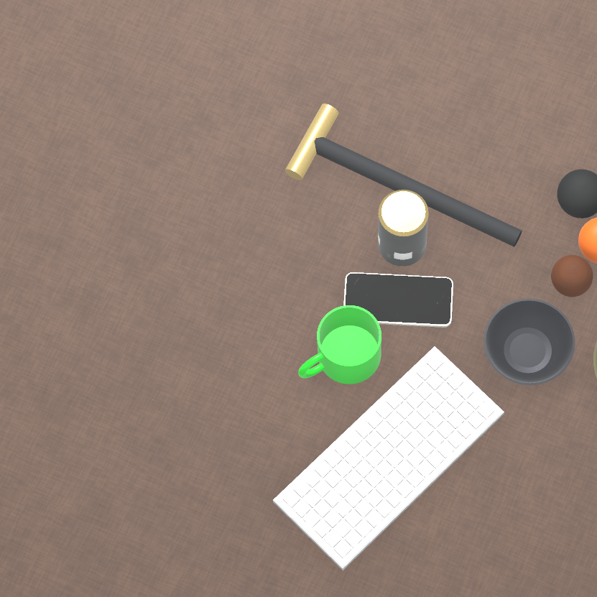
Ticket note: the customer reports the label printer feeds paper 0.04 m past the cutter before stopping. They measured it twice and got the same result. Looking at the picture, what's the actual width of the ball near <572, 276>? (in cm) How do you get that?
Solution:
Distance ≈ 340.3 cm
Opposite edges: (551, 275), (593, 275)
Apparent span = 593 - 551 = 42 px
Focal length ≈ 2540 px
Physical span = distance × apparent span / focal length = 340.3 × 42 / 2540 = 5.6 cm
